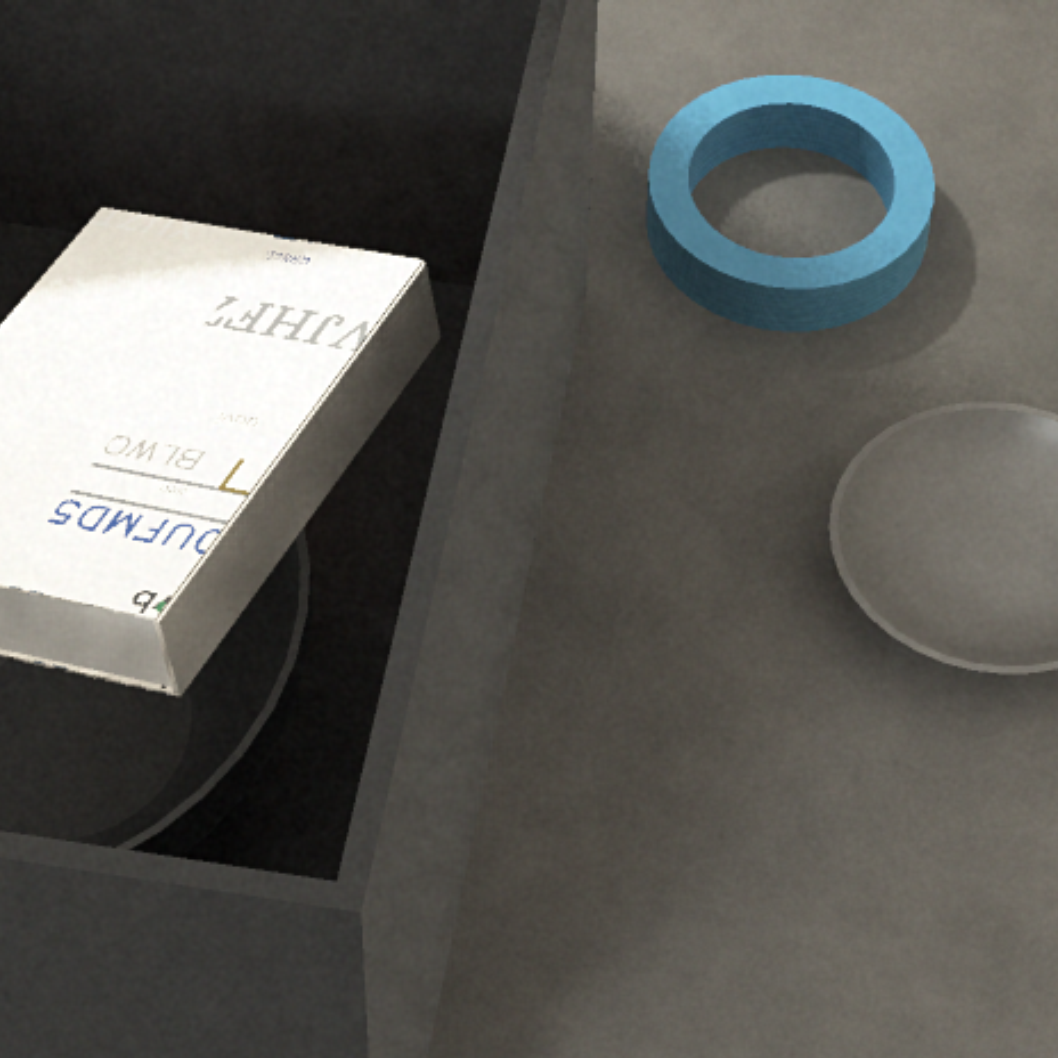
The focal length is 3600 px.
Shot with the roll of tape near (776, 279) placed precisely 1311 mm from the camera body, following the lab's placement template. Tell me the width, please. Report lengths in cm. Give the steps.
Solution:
Depth ≈ 131.1 cm (your figure)
Edges: (649, 183), (929, 223)
Apparent size = √((929 − 649)² + (223 − 183)²) = 283 px
Real size = depth × apparent size ÷ focal length = 131.1 × 283 ÷ 3600 = 10.3 cm
